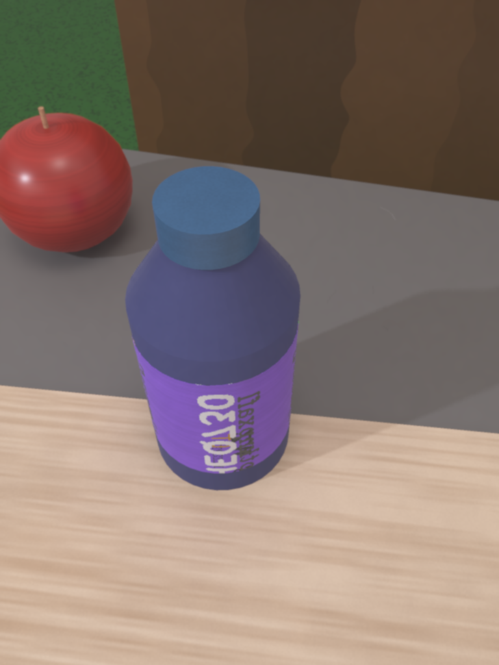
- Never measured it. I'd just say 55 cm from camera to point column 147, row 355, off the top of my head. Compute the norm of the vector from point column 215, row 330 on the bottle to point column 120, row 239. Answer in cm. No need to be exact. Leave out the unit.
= 19
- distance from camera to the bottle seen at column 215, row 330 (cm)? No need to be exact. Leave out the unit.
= 18
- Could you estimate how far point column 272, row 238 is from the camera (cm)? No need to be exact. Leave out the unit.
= 35
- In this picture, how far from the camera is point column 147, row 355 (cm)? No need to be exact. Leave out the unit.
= 20
